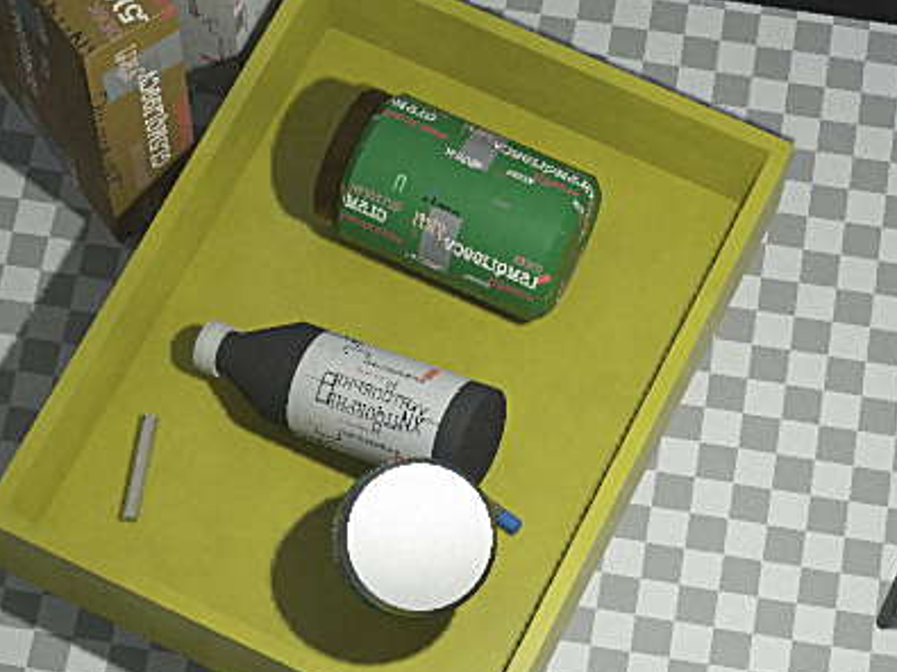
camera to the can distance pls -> 155 cm
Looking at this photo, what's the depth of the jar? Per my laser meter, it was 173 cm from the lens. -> 173 cm
